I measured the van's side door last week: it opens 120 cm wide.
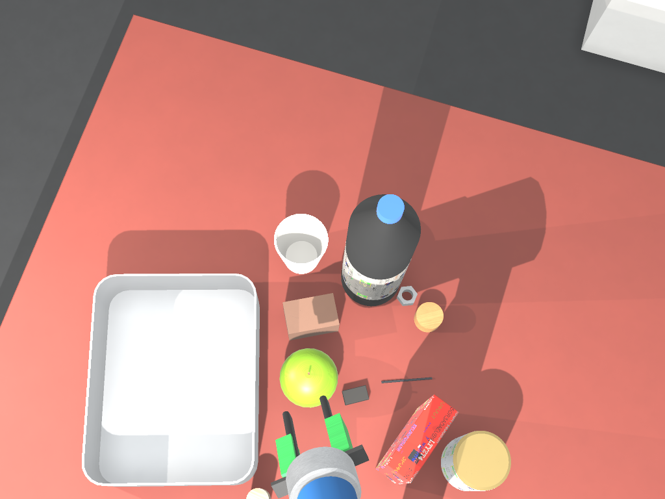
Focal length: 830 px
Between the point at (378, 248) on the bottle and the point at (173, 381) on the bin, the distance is 39 cm.
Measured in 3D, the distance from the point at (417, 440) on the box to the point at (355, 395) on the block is 18.1 cm.
